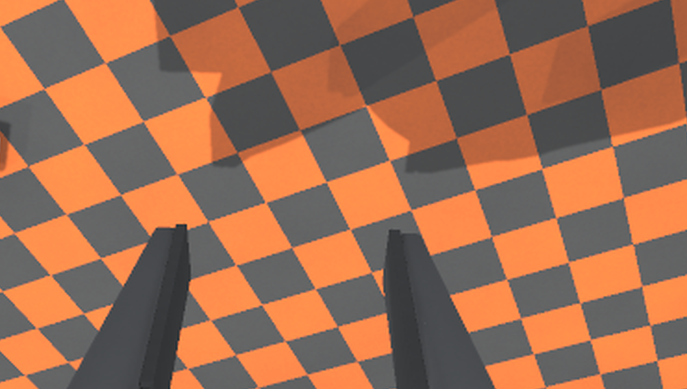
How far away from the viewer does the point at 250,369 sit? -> Measured from the camera, the point at 250,369 is 18.2 centimetres away.
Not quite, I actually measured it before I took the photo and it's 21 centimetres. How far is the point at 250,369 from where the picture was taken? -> The point at 250,369 is at a depth of 21 centimetres.
